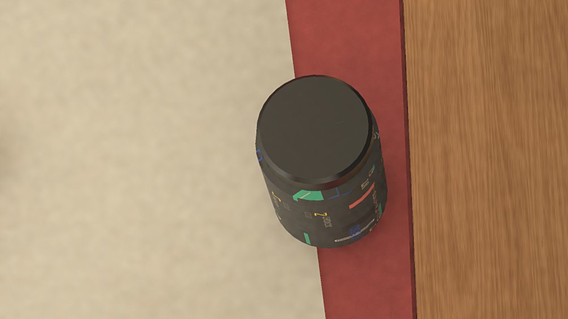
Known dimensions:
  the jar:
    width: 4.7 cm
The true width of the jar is 4.7 cm.
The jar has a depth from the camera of 73.6 cm.
